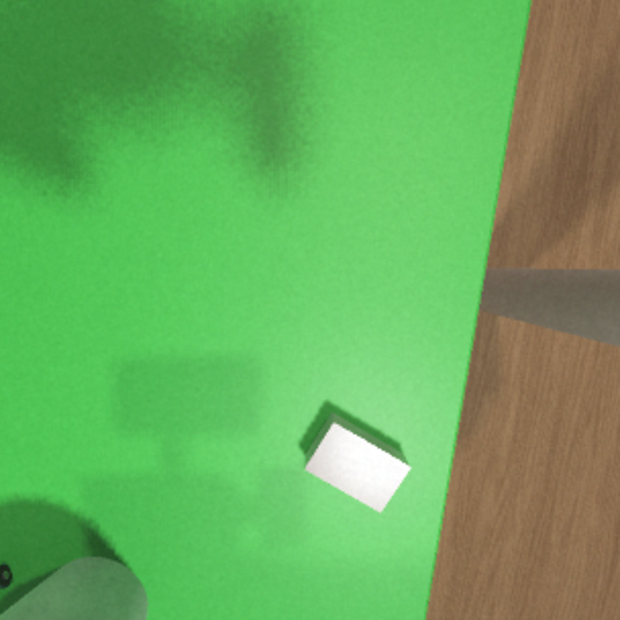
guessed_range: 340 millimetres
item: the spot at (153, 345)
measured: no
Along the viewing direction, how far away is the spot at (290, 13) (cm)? 29.8 centimeters.
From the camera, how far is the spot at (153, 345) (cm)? 31 centimeters.
